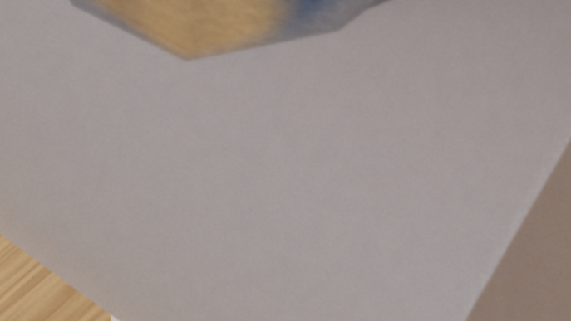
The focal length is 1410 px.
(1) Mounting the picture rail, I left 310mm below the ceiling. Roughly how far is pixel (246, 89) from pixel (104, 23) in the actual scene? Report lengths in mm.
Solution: ~22mm
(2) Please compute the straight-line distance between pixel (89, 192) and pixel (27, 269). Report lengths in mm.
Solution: ~212mm
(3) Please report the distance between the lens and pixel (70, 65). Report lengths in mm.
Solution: ~184mm
